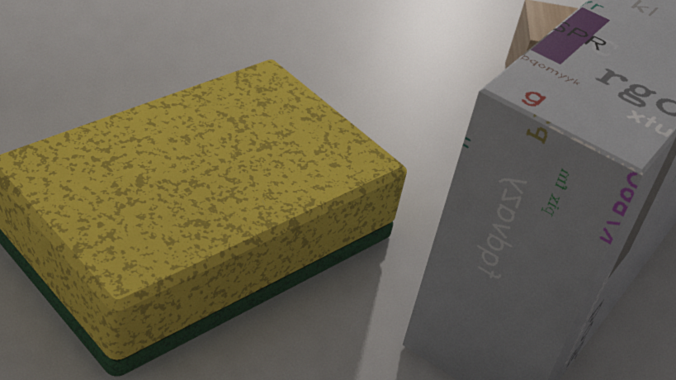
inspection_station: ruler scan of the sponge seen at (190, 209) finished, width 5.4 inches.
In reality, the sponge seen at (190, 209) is 5.4 inches wide.
